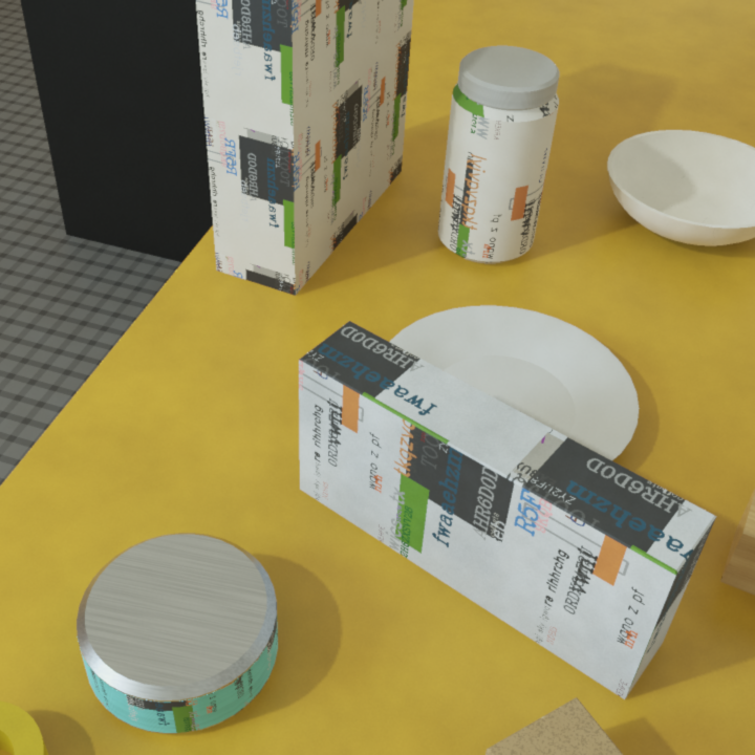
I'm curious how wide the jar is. Something like 6.3 centimetres.
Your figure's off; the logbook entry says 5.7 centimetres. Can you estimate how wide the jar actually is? No need to estimate: it's 5.7 centimetres.
